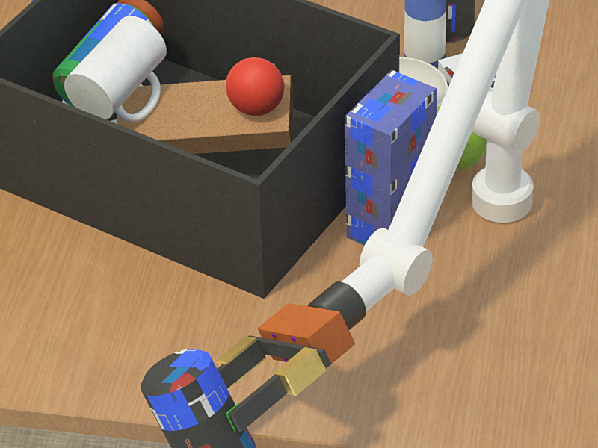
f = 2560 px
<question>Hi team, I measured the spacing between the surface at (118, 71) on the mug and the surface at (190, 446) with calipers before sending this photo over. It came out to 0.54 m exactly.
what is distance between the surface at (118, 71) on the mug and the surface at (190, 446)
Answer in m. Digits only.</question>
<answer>0.54</answer>
